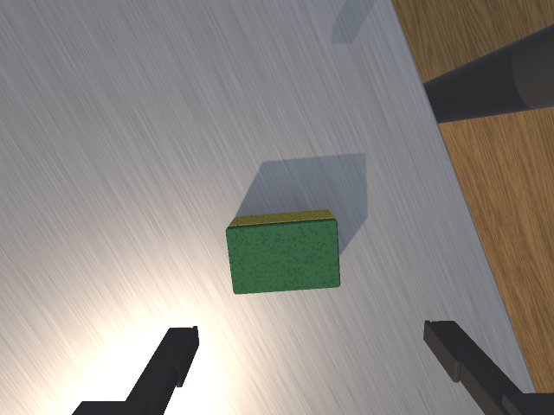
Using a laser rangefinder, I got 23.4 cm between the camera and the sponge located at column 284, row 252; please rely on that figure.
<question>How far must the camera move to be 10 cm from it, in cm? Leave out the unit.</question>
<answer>13.4</answer>
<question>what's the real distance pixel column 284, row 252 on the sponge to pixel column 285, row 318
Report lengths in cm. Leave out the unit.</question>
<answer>9.1</answer>
